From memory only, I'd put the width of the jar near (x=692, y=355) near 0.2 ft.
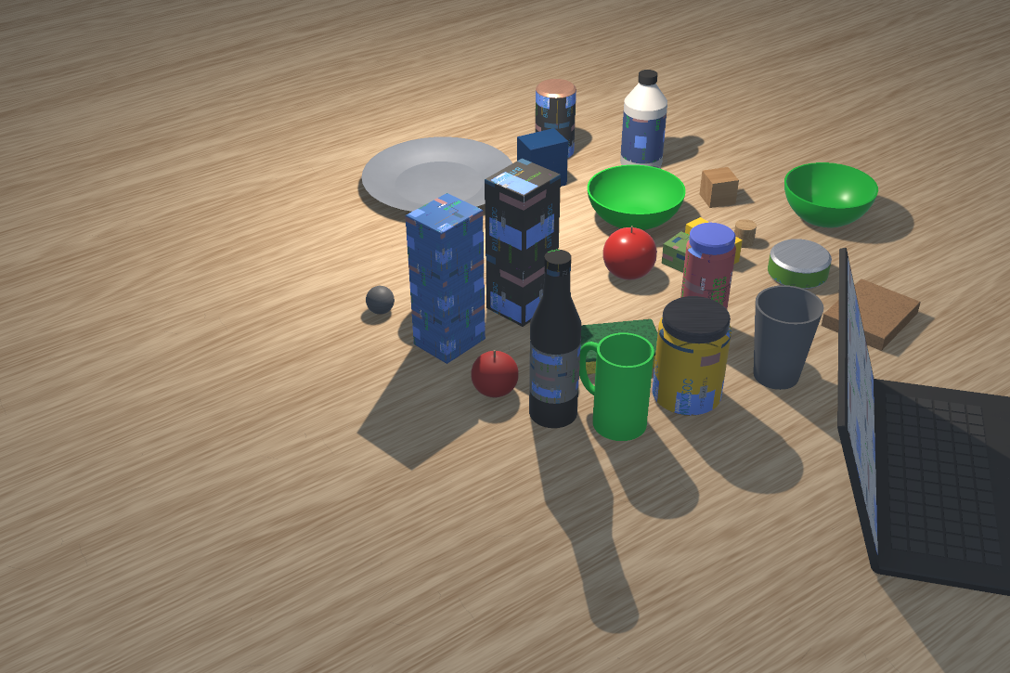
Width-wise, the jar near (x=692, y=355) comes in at 0.3 ft.
